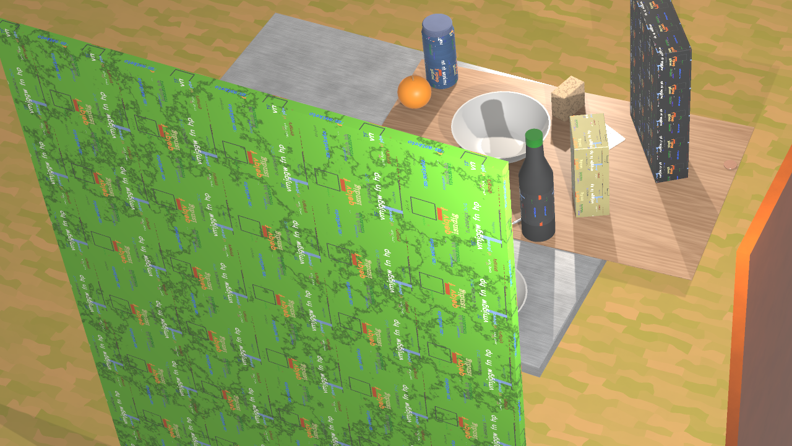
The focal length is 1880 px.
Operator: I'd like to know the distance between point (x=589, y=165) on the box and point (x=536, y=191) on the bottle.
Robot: 0.11 m
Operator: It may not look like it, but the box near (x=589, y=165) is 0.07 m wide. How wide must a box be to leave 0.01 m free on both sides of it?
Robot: 0.09 m
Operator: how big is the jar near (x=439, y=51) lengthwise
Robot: 0.16 m
